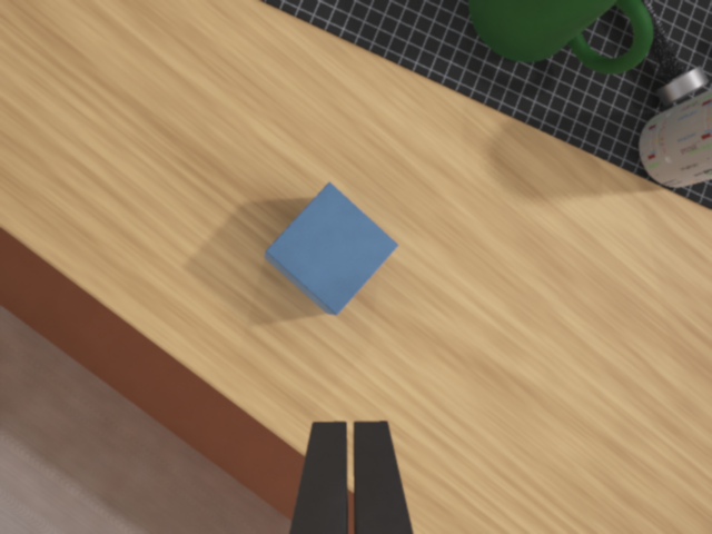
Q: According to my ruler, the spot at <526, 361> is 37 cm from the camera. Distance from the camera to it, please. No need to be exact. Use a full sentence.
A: The spot at <526, 361> is at a depth of 37 cm.
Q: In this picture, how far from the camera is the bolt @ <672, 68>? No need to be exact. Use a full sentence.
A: The depth of the bolt @ <672, 68> is 37 cm.
